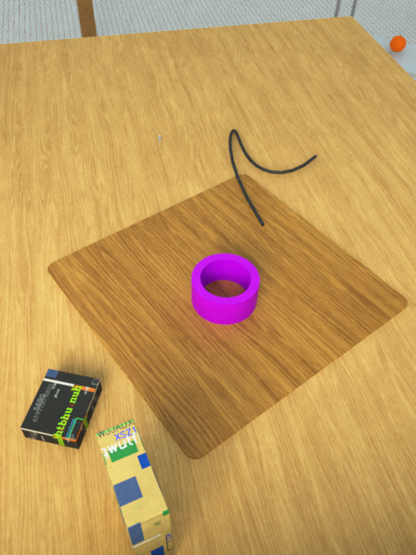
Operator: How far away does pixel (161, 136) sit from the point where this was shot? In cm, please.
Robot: approx. 110.8 centimetres
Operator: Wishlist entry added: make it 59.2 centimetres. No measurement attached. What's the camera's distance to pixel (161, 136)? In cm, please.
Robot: approx. 110.8 centimetres
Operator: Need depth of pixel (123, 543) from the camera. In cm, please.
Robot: approx. 59 centimetres
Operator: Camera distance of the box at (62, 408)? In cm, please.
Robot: approx. 66.5 centimetres
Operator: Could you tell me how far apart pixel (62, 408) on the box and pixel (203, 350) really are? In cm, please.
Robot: approx. 20.9 centimetres
